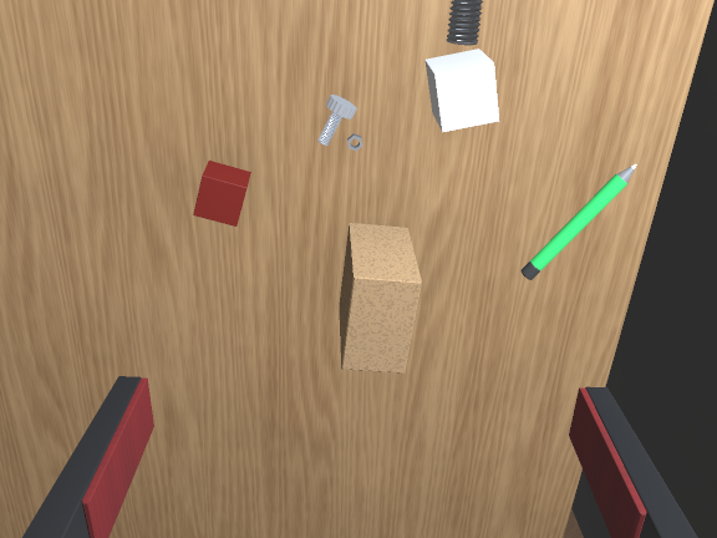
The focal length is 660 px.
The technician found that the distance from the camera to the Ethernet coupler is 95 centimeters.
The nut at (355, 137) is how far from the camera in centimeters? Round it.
44 centimeters.
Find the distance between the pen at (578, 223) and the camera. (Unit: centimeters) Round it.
48 centimeters.
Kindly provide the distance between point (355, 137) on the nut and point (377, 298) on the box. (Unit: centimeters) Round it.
11 centimeters.
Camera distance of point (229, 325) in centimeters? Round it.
52 centimeters.
